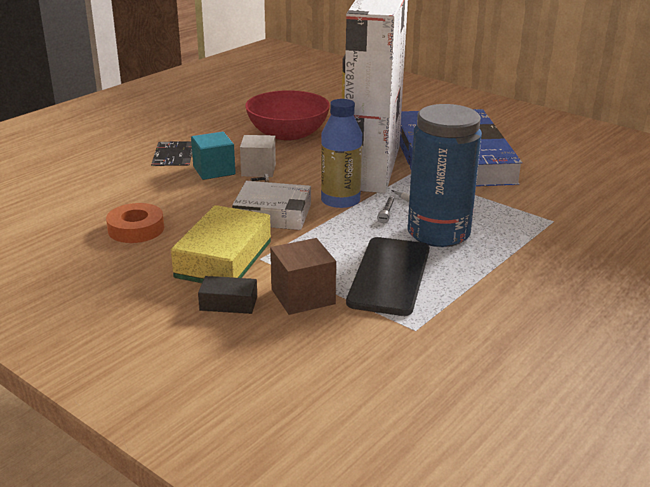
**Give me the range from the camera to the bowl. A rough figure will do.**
131 centimeters.

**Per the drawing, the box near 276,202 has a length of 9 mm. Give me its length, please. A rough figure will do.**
I think there's been a mix-up: it looks like 9 centimeters, not 9 mm.

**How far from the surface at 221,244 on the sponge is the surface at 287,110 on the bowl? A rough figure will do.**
46 centimeters.

